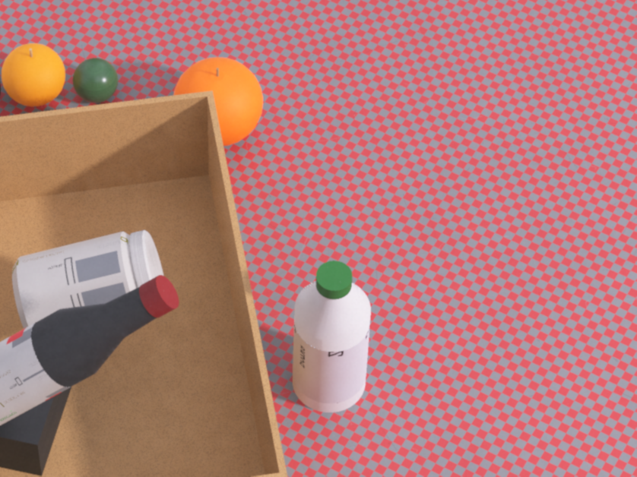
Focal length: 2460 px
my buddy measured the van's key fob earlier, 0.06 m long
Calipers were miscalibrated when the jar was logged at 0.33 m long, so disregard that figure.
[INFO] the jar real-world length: 0.13 m
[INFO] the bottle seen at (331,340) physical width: 0.06 m
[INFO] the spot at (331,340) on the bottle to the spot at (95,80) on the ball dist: 0.41 m
